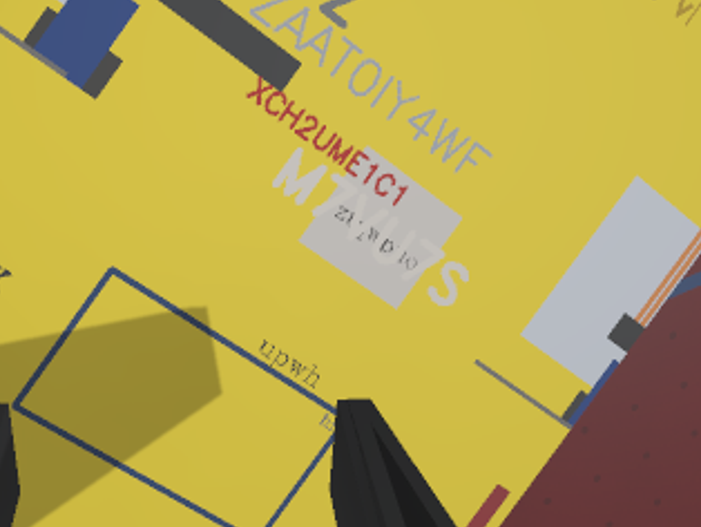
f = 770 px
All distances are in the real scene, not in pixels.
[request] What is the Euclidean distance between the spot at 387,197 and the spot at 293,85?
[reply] 2.4 cm
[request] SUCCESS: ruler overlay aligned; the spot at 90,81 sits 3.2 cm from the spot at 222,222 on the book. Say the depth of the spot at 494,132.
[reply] 14.1 cm
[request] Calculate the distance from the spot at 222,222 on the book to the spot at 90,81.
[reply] 3.2 cm
